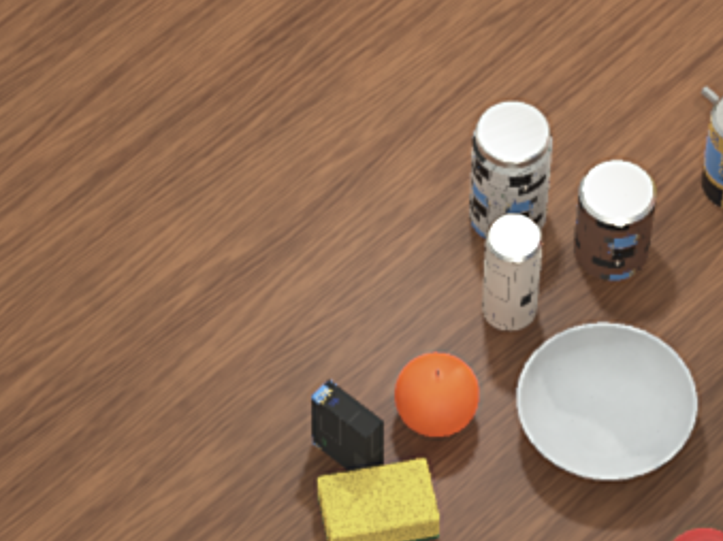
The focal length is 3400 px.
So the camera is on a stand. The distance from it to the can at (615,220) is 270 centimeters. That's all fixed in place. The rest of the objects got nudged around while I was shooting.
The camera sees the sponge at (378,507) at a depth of 263 centimeters.
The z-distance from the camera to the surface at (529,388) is 270 centimeters.
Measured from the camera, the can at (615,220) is 270 centimeters away.
